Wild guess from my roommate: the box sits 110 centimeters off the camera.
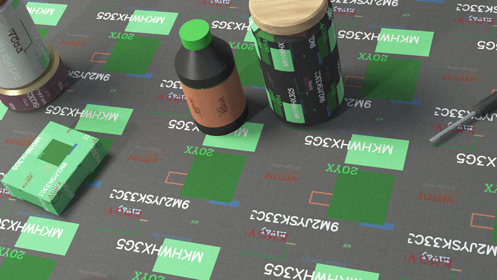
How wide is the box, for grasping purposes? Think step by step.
Distance ≈ 91.3 cm
Opposite edges: (27, 202), (80, 132)
Apparent span = √((80 − 27)² + (202 − 132)²) = 88 px
Focal length ≈ 860 px
True span = distance × apparent span ÷ focal length = 91.3 × 88 ÷ 860 = 9.3 cm
